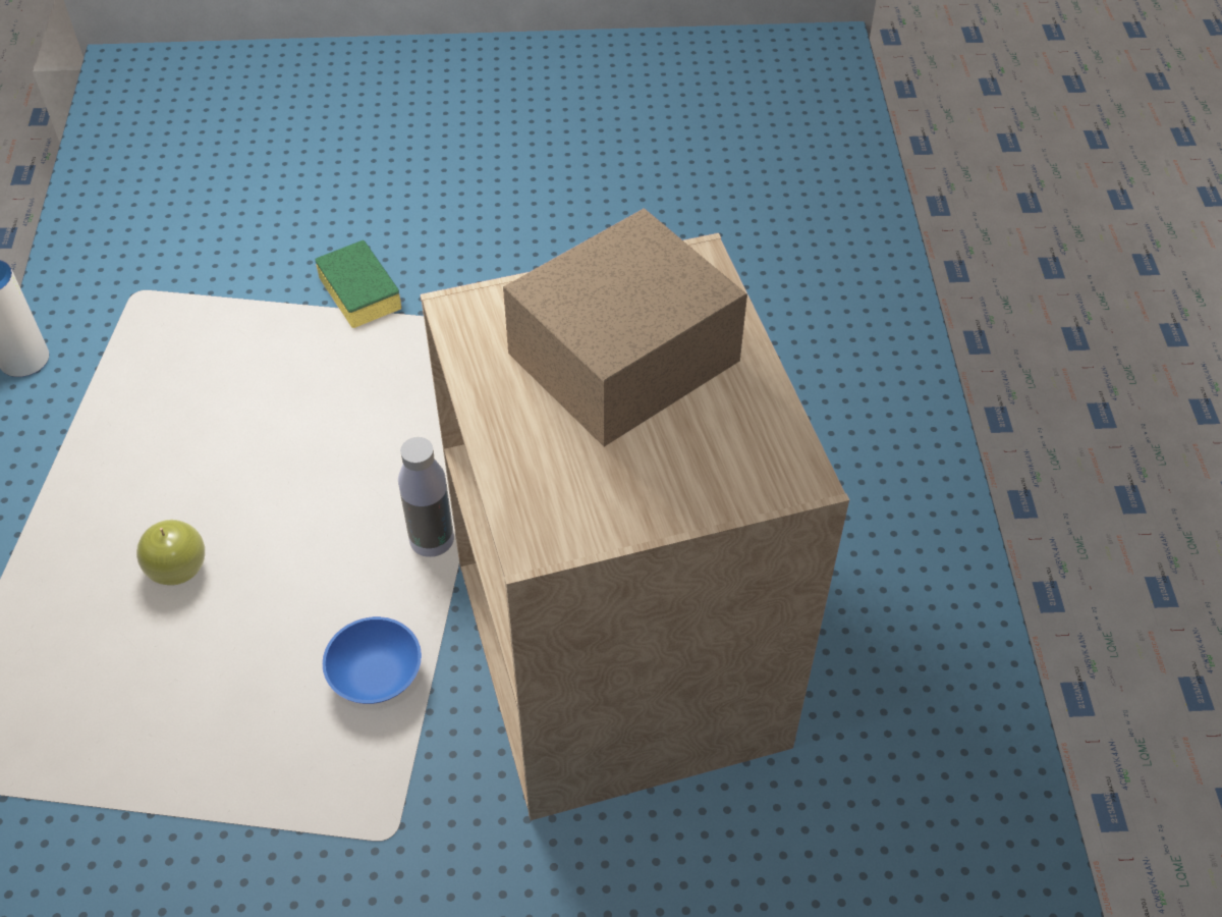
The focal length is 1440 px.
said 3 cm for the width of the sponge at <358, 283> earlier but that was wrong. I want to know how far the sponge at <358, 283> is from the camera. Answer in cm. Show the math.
Physical span: about 6.8 cm
Endpoints: (333, 300), (382, 267)
Apparent span = sqrt((382 - 333)^2 + (300 - 267)^2) = 59 px
Depth = focal length * physical span / apparent span = 1440 * 6.8 / 59 = 166.0 cm
